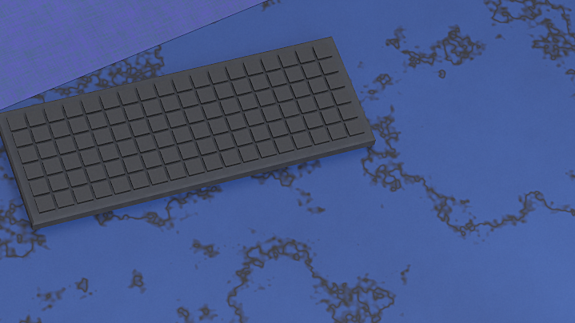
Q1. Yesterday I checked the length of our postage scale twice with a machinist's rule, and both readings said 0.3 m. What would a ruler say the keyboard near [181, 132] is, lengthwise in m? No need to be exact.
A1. 0.4

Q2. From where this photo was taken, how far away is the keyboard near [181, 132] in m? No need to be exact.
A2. 2

